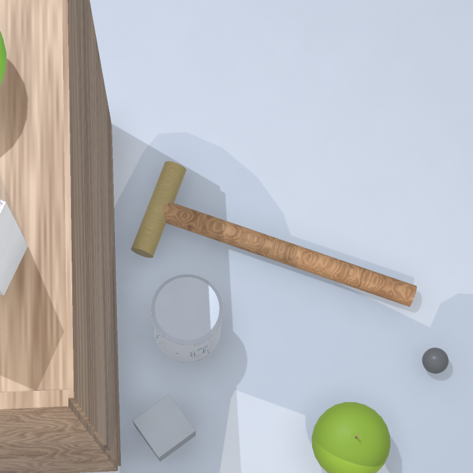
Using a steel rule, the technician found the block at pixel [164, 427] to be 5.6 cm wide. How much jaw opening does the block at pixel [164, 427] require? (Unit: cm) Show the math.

True size = 5.6 cm (your figure)
There's nothing to calculate: the width is 5.6 cm.
